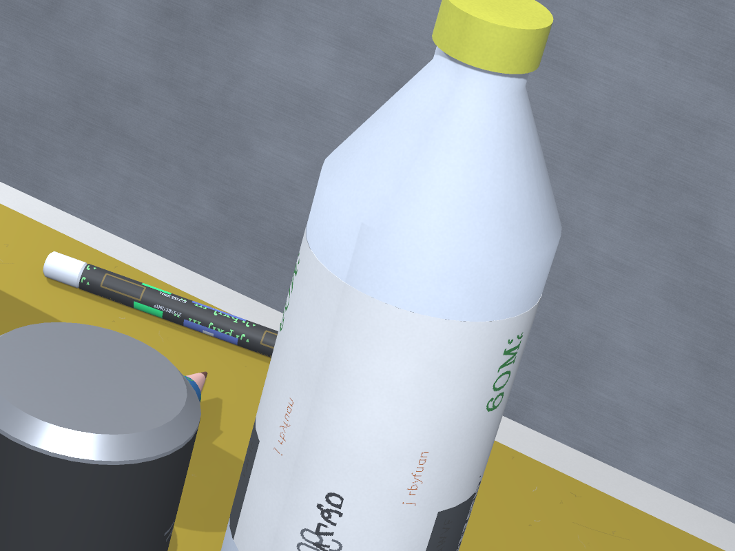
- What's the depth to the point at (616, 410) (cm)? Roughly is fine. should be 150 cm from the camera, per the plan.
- 114 cm
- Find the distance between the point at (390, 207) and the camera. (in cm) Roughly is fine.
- 57 cm
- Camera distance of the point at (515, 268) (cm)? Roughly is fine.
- 58 cm
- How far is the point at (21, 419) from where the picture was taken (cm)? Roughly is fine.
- 45 cm
